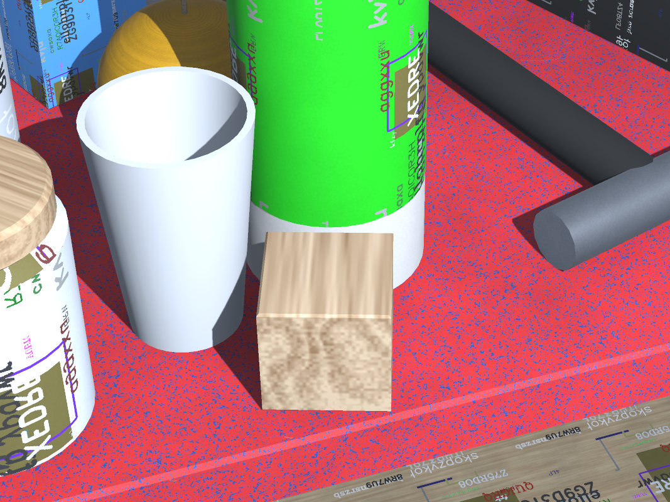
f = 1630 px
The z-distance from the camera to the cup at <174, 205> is 23 inches.
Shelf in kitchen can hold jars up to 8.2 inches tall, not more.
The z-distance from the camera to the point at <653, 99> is 30.3 inches.
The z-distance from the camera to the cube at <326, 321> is 23 inches.
